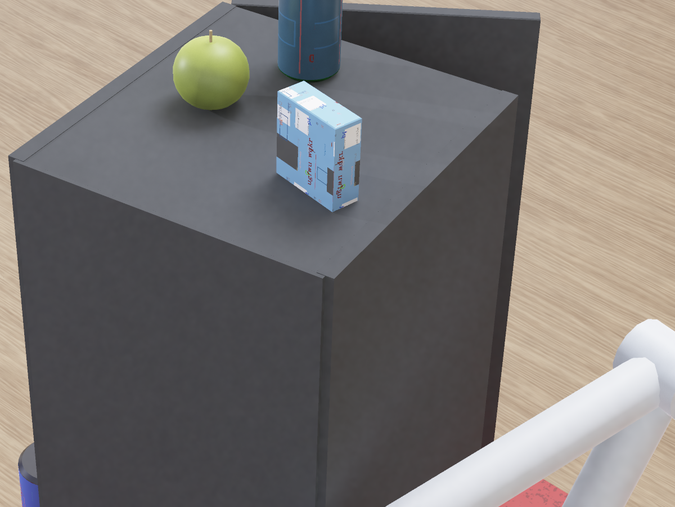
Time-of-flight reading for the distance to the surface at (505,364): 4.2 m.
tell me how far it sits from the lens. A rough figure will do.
4.2 m.
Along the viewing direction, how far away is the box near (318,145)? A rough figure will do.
1.8 m.
